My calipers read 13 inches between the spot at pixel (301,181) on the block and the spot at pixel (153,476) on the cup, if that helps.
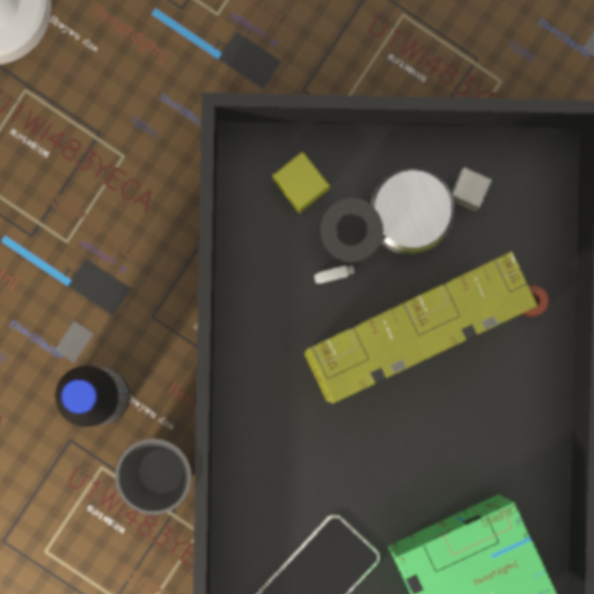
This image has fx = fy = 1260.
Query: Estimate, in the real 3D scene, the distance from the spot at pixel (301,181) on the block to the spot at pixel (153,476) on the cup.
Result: 13 inches
